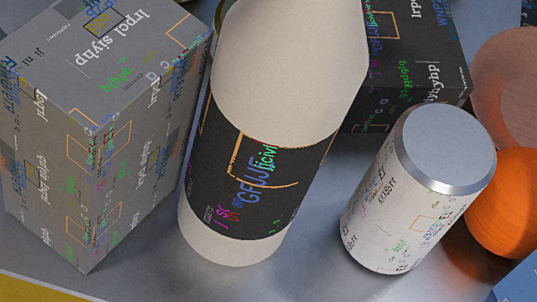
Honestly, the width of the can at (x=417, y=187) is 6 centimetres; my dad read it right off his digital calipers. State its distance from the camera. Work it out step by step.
Actual size = 6.0 cm (given)
Edge pixels: (375, 158), (456, 219)
Apparent size = sqrt((456 - 375)^2 + (219 - 158)^2) = 101 px
Focal length ≈ 830 px
Distance = focal length * actual size / apparent size = 830 * 6.0 / 101 = 49.3 cm
